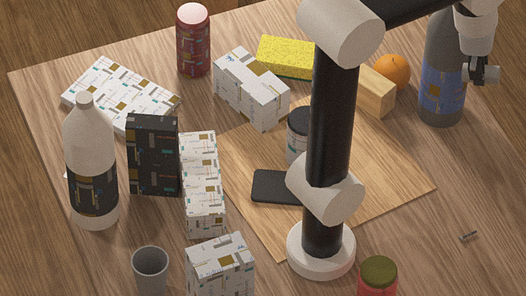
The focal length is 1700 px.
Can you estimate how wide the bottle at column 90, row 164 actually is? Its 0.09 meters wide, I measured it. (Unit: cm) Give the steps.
Actual size = 9.0 cm, as given
No estimate is needed, so the answer is 9.0 cm.
